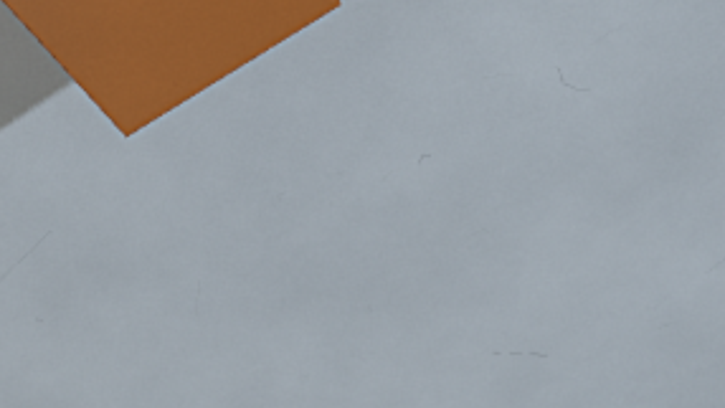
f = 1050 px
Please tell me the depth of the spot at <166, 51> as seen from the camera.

The camera sees the spot at <166, 51> at a depth of 20.3 cm.

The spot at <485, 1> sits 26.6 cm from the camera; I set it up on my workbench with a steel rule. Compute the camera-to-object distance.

Seen from the camera, the spot at <485, 1> lies at a depth of 26.6 cm.

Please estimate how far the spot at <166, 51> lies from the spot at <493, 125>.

The direct distance between the spot at <166, 51> and the spot at <493, 125> works out to 11.3 cm.

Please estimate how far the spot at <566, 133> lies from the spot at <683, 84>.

As the crow flies, the spot at <566, 133> to the spot at <683, 84> is 3.2 cm.

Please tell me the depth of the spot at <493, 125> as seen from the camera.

The distance from the camera to the spot at <493, 125> is 28.9 cm.

